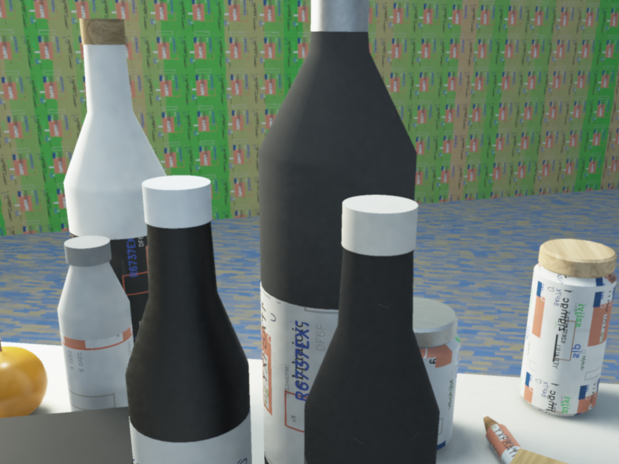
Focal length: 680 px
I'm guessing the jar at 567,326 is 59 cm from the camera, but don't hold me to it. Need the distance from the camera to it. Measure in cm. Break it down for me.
True size: about 14.3 cm
Edge pixels: (555, 414), (580, 239)
Size in the image = sqrt((580 - 555)^2 + (414 - 239)^2) = 177 px
Depth = focal length * true size / size in the image = 680 * 14.3 / 177 = 54.9 cm
